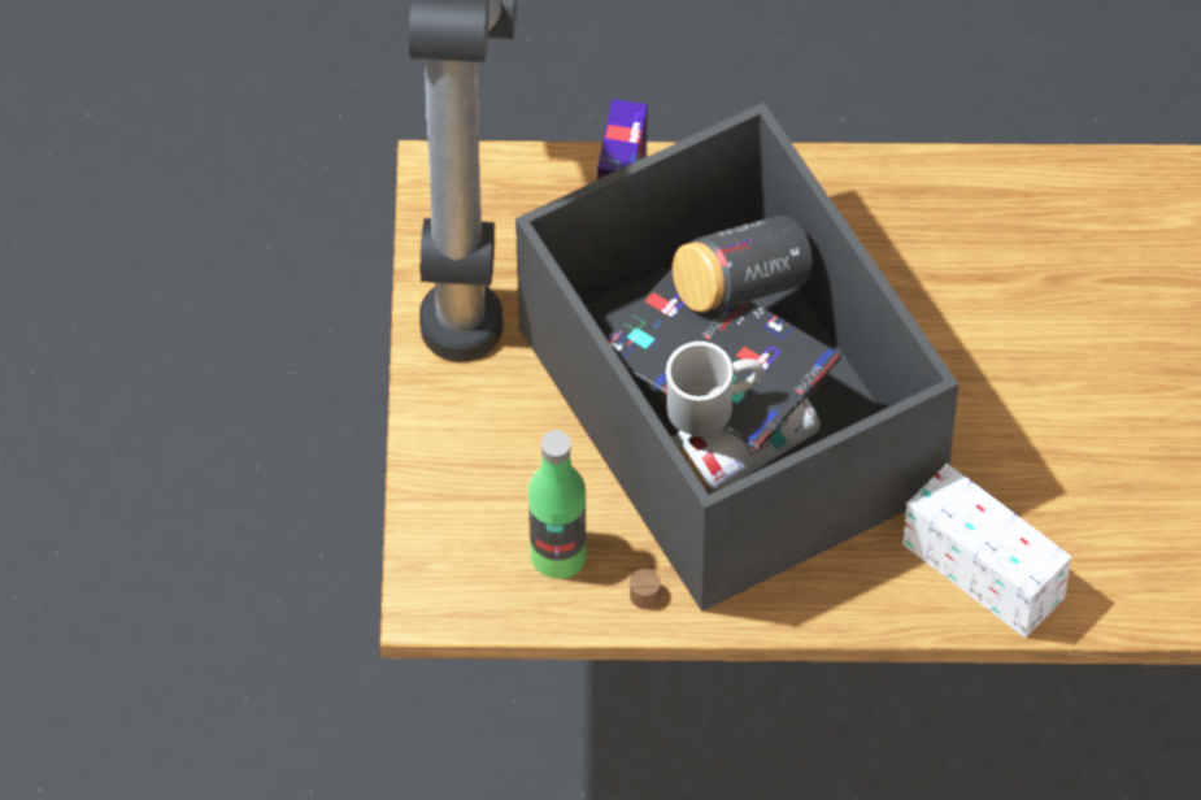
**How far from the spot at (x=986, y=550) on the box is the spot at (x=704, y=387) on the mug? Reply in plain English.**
Measured point to point, the spot at (x=704, y=387) on the mug and the spot at (x=986, y=550) on the box are 34cm apart.

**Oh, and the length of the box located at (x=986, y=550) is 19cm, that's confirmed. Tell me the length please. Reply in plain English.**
The overall length of the box located at (x=986, y=550) works out to 19cm.

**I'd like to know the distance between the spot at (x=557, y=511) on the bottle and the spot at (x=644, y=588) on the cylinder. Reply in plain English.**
The 3D distance between the spot at (x=557, y=511) on the bottle and the spot at (x=644, y=588) on the cylinder comes to 15cm.

